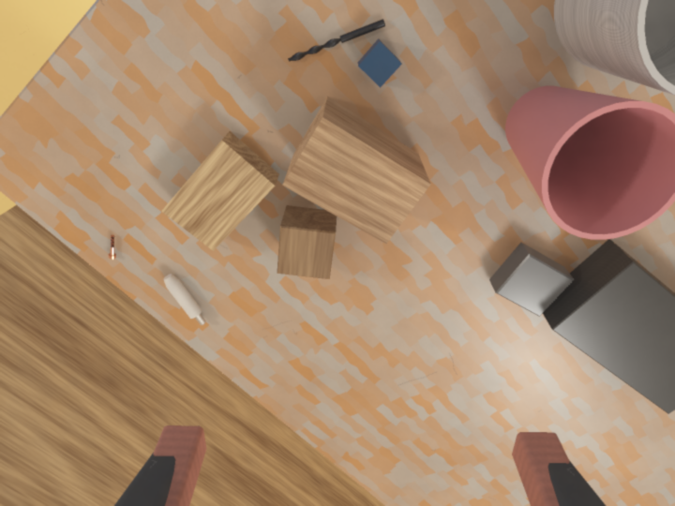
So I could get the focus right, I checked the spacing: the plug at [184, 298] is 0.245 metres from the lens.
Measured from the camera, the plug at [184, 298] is 0.245 metres away.
